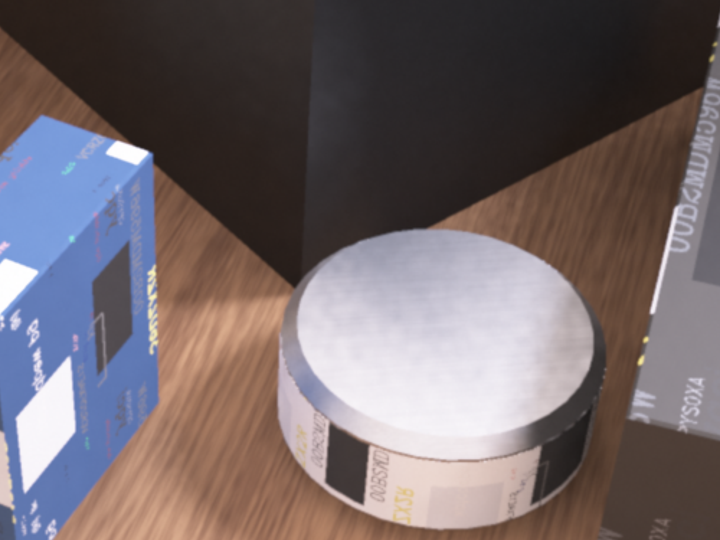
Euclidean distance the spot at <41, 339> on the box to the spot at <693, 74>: 28 centimeters.
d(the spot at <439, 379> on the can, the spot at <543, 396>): 3 centimeters.
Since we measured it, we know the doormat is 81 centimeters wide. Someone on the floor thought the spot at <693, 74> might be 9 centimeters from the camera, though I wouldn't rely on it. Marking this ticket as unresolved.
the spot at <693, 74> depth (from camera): 60 centimeters.
